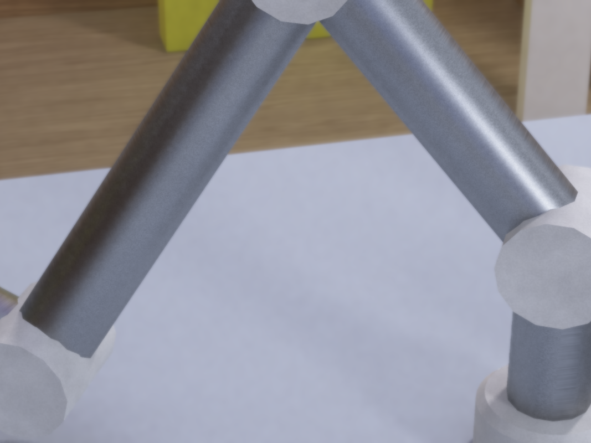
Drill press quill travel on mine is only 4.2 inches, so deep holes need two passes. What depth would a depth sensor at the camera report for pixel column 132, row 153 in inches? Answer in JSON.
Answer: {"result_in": 25.8}
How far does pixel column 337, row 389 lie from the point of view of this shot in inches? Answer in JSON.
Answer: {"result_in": 30.4}
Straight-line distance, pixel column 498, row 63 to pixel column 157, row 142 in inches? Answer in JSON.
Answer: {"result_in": 94}
